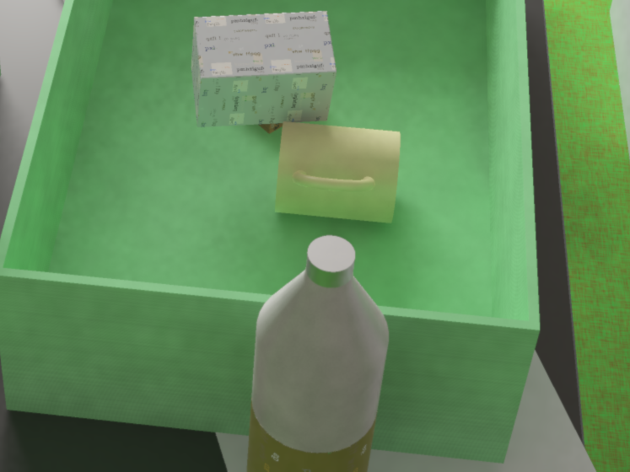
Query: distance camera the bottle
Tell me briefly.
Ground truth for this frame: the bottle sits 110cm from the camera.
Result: Using the given value, 110cm.
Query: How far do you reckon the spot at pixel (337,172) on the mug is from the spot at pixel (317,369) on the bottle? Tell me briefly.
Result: Straight line: 41.1cm.
